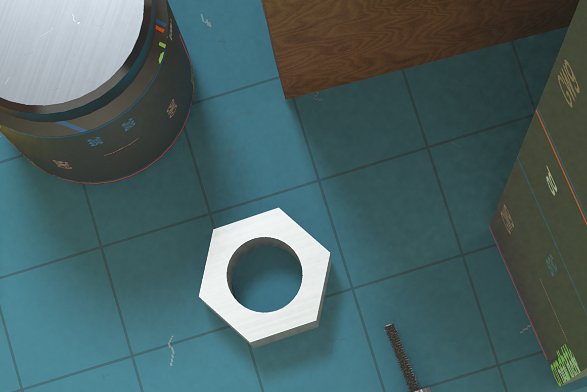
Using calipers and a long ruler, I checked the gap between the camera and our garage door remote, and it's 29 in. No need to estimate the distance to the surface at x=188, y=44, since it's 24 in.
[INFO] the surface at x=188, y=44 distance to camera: 24 in
